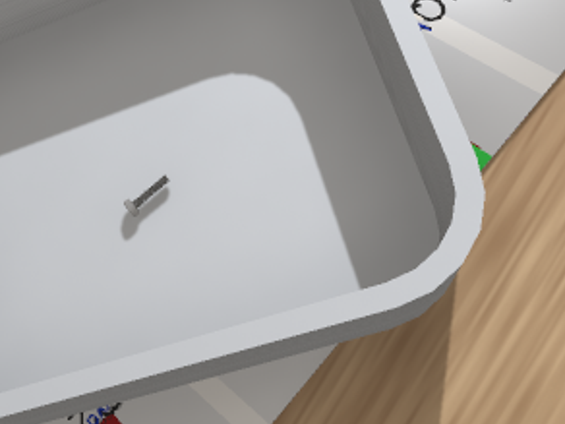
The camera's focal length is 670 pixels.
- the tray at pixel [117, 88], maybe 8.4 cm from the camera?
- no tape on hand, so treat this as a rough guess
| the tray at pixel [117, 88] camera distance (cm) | 28.5 |
